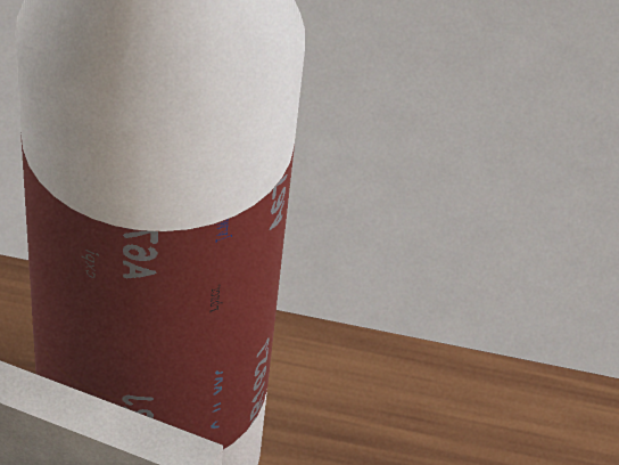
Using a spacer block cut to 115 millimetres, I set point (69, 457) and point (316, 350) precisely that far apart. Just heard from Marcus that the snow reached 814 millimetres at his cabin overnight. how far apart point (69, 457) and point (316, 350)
115 millimetres.

